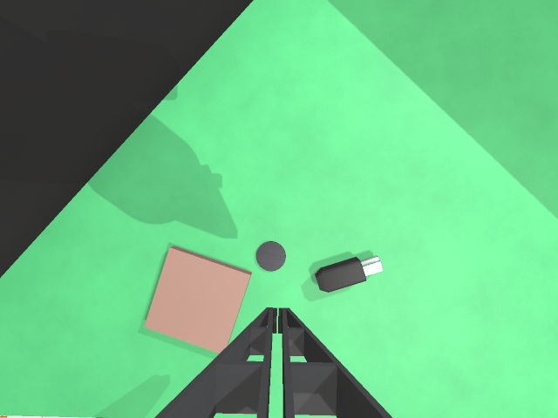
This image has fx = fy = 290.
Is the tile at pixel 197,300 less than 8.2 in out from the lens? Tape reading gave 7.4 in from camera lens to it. yes
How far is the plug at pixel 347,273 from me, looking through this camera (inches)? 7.1 in
